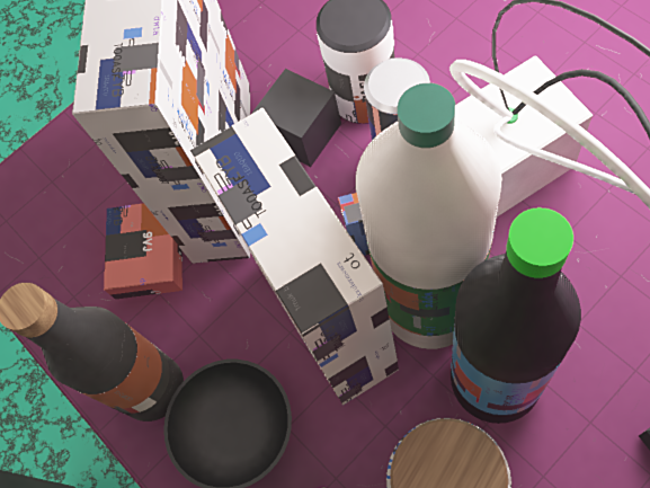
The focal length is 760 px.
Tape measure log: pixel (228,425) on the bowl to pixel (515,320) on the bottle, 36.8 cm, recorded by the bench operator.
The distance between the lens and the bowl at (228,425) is 76 cm.
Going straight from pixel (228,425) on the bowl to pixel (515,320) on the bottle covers 36.8 cm.
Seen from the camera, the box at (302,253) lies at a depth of 54.7 cm.
